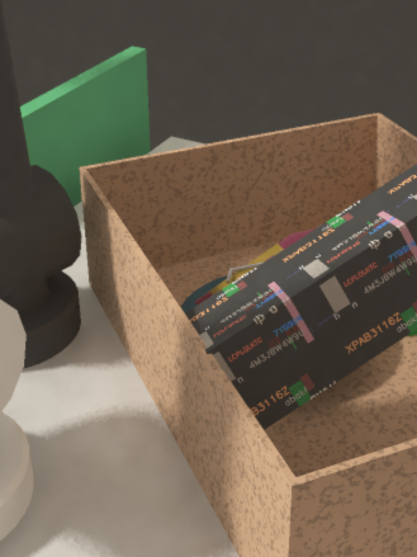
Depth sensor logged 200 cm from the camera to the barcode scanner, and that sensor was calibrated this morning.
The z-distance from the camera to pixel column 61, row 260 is 74.7 cm.
